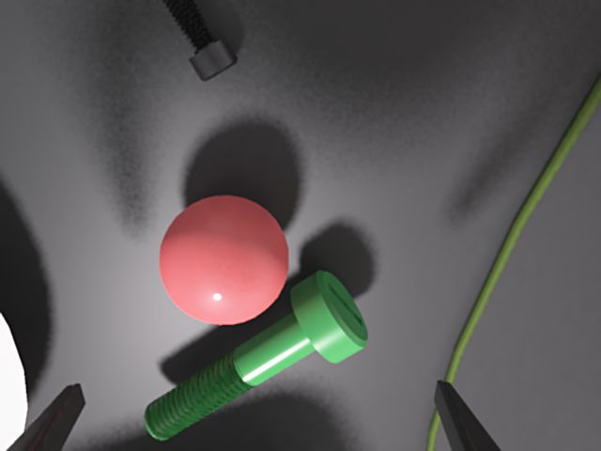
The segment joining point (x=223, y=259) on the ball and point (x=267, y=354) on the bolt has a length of 5 cm.
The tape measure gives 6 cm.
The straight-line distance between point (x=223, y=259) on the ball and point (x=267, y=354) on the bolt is 6 cm.
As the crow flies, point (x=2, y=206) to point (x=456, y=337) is 21 cm.
